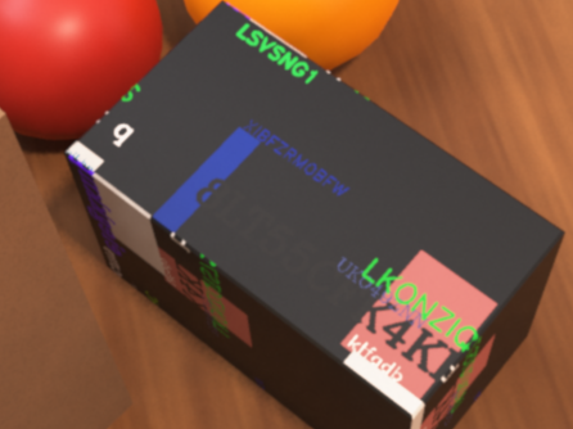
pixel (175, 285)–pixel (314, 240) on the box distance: 5.7 cm
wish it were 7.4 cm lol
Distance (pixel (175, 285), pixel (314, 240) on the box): 5.7 cm
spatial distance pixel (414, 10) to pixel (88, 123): 12.7 cm
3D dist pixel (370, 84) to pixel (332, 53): 3.7 cm
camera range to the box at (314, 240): 33.3 cm
